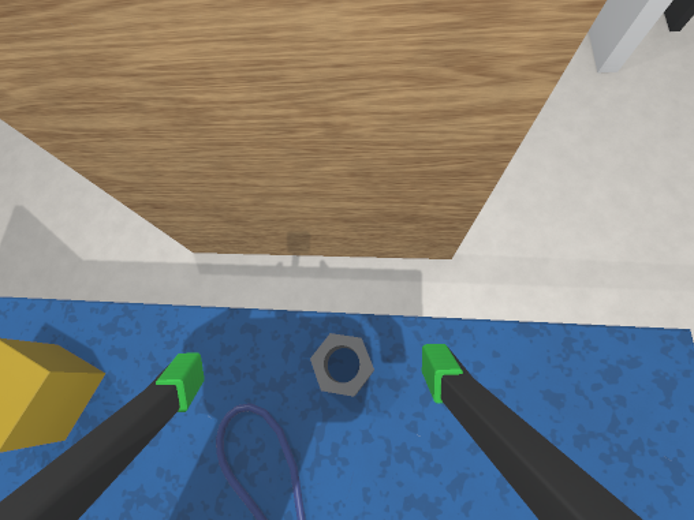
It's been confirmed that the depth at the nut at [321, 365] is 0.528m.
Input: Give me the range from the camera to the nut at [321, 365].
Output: It's 0.528m away.
